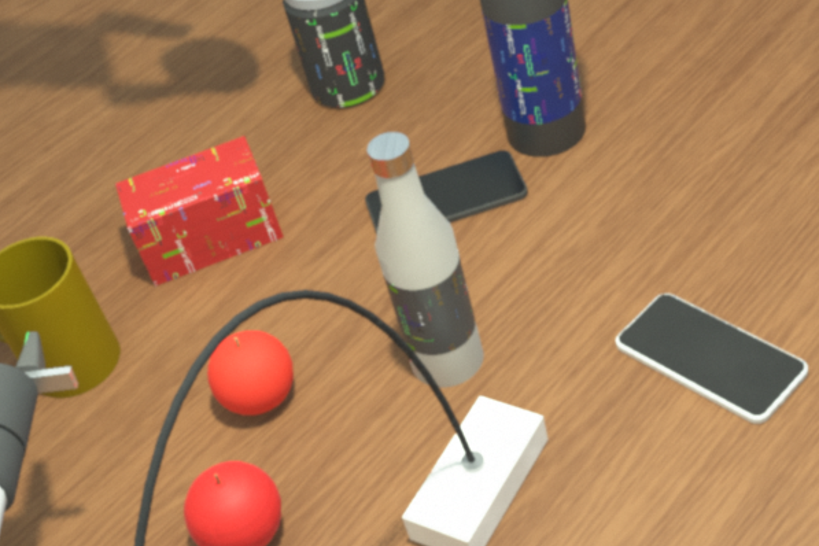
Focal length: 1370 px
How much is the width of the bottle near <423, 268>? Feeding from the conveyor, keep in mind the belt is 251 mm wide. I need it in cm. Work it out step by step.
Distance from the camera ≈ 102.2 cm
Edges: (381, 268), (457, 249)
Size in the image = √((457 - 381)² + (268 - 249)²) = 78 px
Physical size = distance from the camera · size in the image / focal length = 102.2 · 78 / 1370 = 5.8 cm
